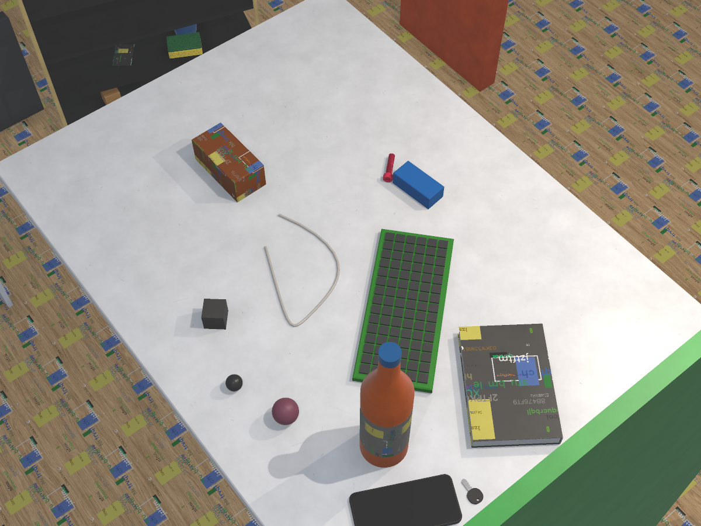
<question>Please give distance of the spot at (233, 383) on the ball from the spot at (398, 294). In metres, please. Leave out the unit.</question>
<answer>0.32</answer>
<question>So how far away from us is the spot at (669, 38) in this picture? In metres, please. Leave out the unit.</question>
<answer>3.22</answer>
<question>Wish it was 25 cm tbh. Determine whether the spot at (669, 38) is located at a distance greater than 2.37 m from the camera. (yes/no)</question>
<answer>Yes</answer>
